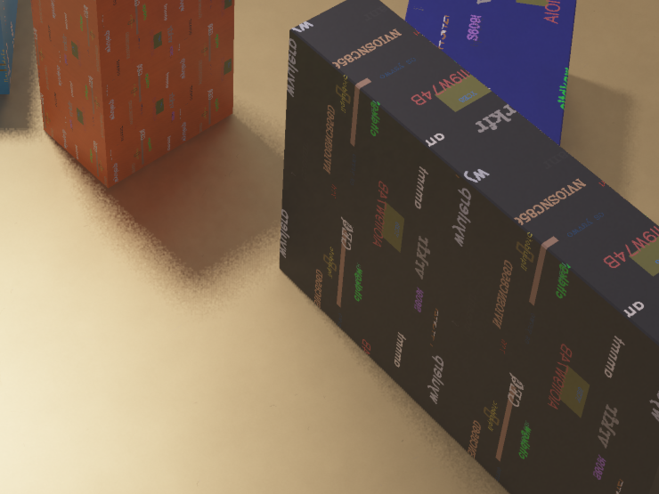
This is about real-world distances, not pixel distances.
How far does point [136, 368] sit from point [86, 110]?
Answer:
159mm
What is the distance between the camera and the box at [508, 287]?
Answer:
825mm
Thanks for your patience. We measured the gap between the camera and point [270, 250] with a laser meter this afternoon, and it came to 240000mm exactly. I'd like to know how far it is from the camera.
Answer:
240000mm can't be right. It looks like about 1020mm.
